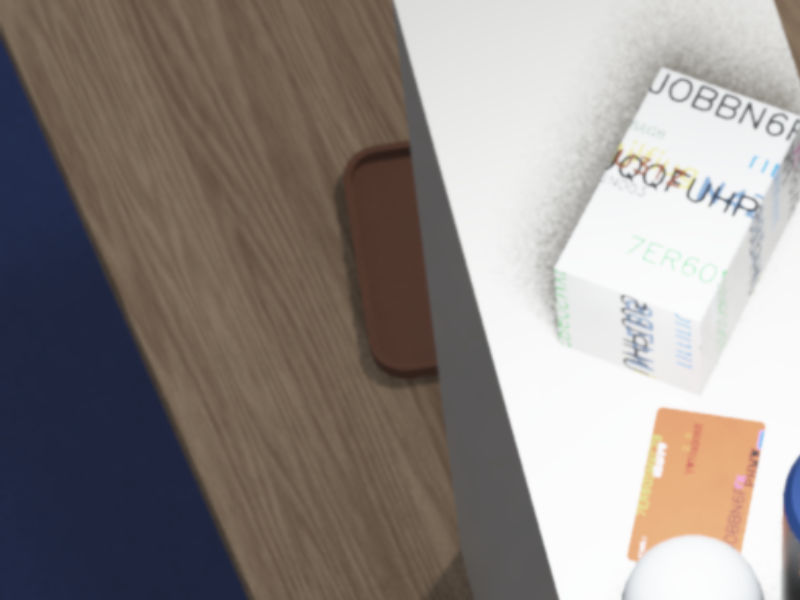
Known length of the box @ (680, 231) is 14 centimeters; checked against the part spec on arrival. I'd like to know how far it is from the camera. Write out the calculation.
True size = 14.0 cm (from the question)
Endpoints: (612, 362), (745, 98)
Size in pixels = sqrt((745 - 612)**2 + (362 - 98)**2) = 296 px
Focal length ~ 3870 px
Depth = focal length * true size / size in pixels = 3870 * 14.0 / 296 = 183.0 cm
